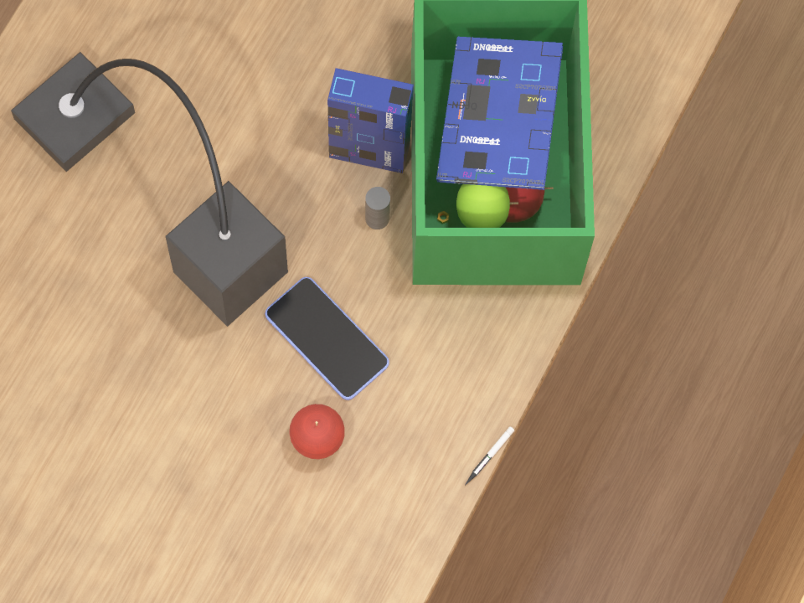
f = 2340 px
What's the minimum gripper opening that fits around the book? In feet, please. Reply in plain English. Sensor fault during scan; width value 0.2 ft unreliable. 0.4 ft, roughly.
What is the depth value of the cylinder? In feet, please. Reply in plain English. Approximately 9 ft.
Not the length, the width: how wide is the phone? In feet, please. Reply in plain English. roughly 0.2 ft
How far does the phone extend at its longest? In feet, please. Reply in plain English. That's around 0.5 ft.
